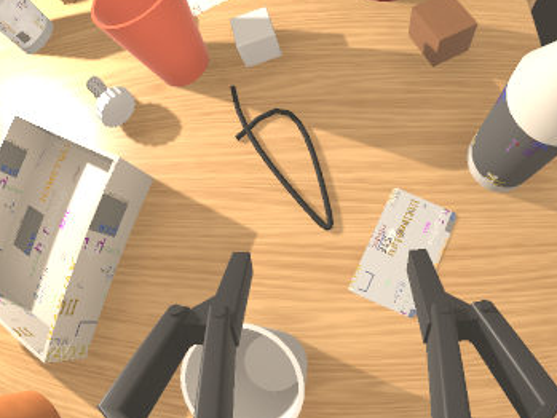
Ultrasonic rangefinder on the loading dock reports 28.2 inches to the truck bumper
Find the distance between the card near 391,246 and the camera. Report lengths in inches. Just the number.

11.3

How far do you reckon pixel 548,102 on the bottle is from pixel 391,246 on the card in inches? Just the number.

6.2

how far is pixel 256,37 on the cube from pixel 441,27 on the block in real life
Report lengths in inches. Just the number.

6

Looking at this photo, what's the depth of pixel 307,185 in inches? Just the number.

12.3

